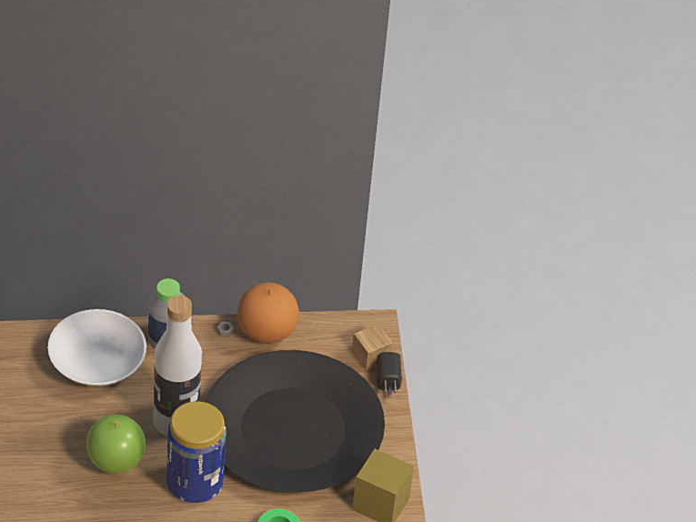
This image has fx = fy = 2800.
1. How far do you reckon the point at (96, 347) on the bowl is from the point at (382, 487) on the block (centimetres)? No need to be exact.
46 cm
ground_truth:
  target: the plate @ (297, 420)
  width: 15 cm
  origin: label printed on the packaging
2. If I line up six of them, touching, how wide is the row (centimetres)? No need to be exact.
90 cm
